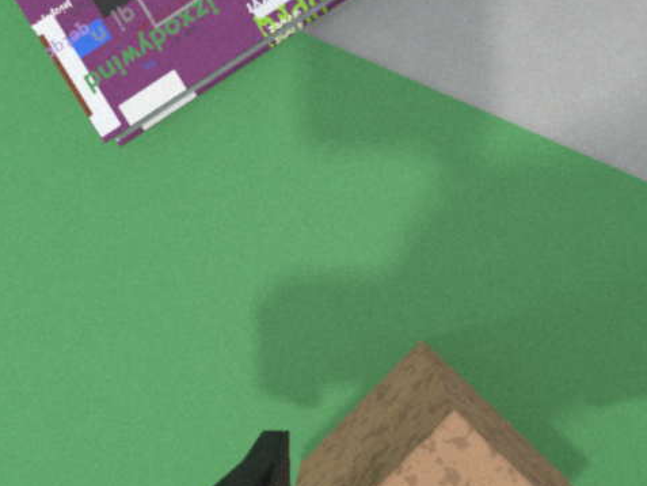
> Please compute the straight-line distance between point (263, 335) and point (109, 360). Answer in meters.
roughly 0.059 m
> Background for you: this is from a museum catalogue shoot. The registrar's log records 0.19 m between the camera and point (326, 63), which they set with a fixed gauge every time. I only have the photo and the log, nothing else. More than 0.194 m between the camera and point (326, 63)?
no
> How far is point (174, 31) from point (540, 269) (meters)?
roughly 0.146 m
